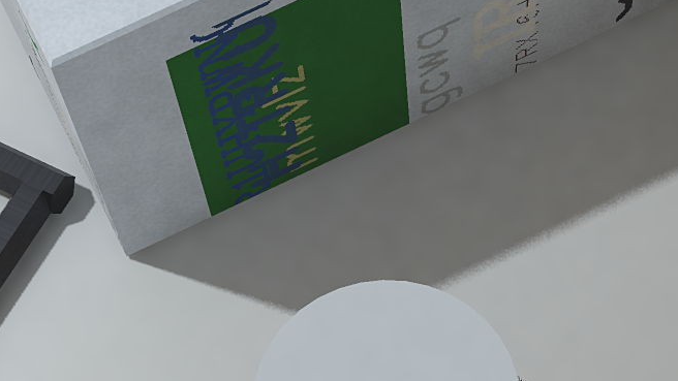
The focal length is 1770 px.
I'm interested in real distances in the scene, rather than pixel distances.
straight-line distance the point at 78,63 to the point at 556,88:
10.9 cm.
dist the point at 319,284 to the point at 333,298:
13.1 cm.
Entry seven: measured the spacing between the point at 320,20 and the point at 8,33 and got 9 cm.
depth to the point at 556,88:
35 cm.
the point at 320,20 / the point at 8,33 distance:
9 cm.
